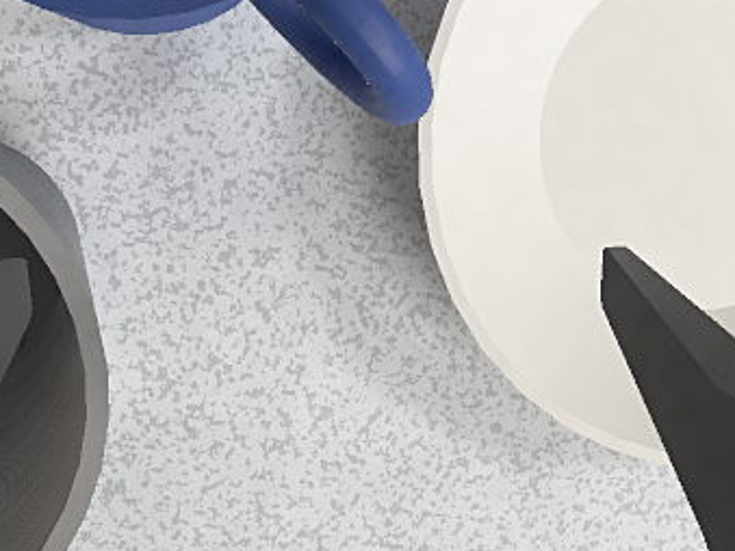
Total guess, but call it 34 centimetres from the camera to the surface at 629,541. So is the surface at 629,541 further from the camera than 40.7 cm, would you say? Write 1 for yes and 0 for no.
0
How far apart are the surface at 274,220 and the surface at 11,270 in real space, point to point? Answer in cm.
13.6
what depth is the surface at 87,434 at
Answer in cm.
15.2
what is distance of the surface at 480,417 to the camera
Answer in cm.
28.2
